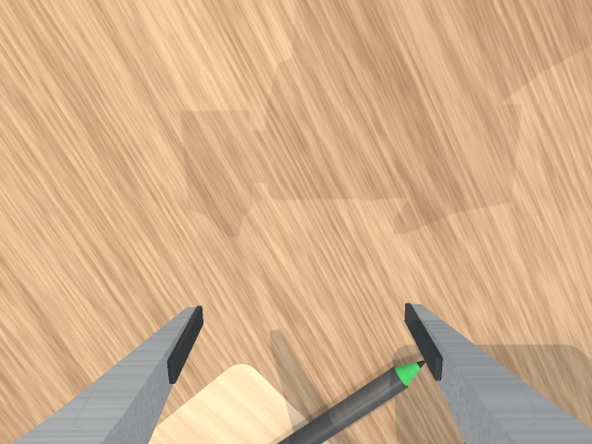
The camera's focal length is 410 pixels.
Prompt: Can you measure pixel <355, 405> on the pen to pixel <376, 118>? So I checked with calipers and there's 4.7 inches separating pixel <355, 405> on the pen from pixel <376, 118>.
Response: No need to estimate: it's 4.7 inches.

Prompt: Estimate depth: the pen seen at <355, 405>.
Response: 6.8 inches.

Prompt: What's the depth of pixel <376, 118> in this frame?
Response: The depth is 6.1 inches.

